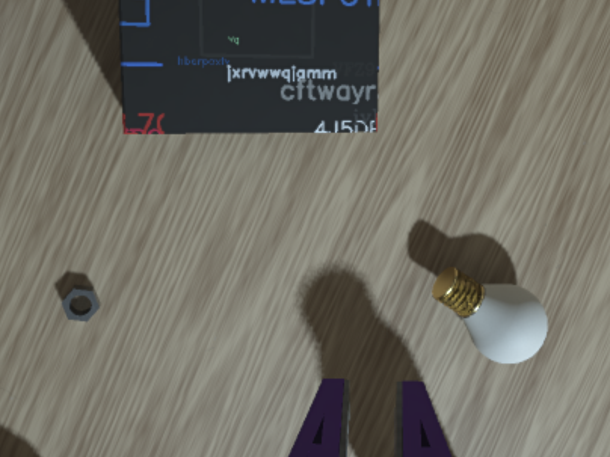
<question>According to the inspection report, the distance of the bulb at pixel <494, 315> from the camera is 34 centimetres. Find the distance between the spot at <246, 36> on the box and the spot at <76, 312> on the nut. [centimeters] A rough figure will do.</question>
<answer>Roughly 14 centimetres.</answer>
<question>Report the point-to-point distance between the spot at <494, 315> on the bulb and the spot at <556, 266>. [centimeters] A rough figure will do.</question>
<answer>Roughly 6 centimetres.</answer>
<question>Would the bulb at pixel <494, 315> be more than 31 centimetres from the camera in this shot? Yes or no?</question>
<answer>Yes.</answer>
